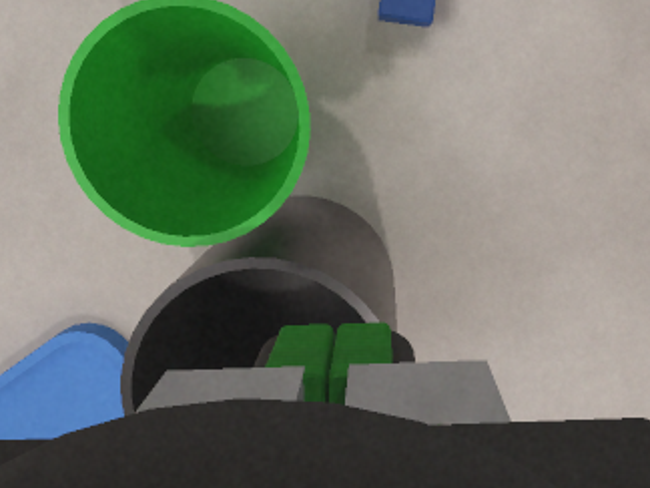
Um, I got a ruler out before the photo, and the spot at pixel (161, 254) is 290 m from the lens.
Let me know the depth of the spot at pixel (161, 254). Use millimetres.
I think there's been a mix-up: it looks like 290 millimeters, not 290 m.

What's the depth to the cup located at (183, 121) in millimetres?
The depth is 263 millimeters.

